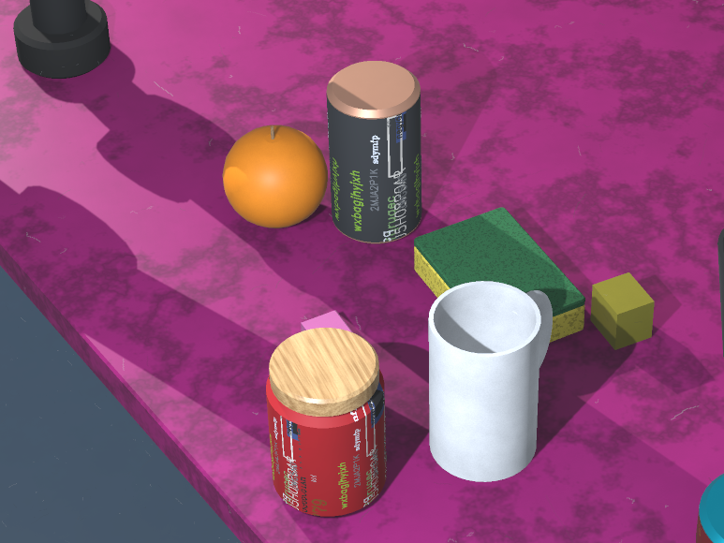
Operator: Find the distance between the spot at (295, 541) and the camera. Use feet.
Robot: 4.6 feet
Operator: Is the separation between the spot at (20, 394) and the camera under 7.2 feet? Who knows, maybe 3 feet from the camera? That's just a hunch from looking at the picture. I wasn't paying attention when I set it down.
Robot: no
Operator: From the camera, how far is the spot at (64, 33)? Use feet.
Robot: 5.8 feet
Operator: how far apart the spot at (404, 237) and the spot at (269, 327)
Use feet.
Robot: 0.4 feet
